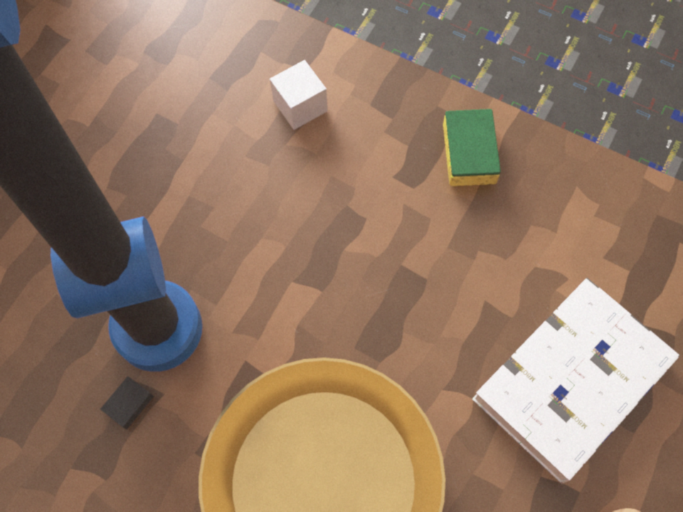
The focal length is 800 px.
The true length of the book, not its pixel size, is 18.2 cm.
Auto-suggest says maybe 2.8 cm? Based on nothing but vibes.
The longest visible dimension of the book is 18.2 cm.
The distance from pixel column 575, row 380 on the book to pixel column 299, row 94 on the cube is 44.5 cm.
